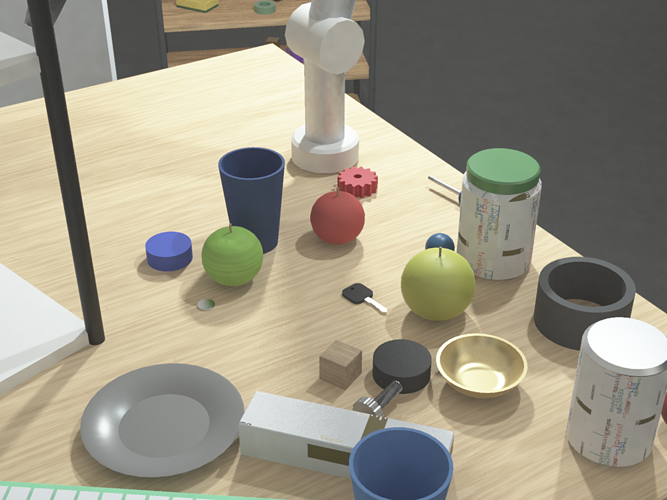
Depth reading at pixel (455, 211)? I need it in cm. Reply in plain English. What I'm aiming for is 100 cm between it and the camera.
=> Looks like 119.5 cm.
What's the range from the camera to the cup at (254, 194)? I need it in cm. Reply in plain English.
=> Approximately 106.6 cm.
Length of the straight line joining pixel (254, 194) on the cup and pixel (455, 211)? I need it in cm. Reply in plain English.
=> Around 26.3 cm, point to point.
